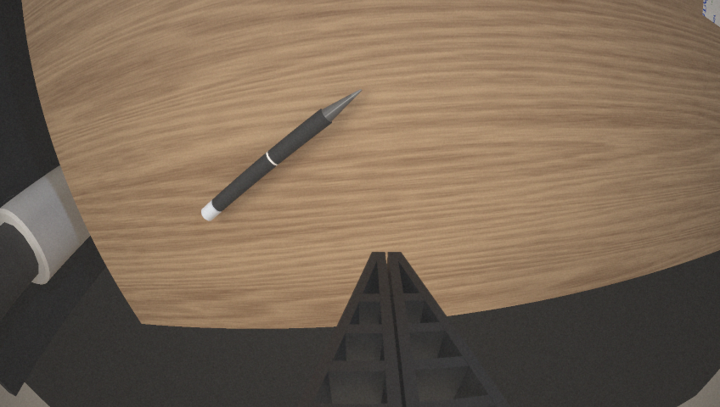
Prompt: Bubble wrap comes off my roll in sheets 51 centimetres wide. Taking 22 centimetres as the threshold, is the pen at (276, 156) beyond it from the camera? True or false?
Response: false

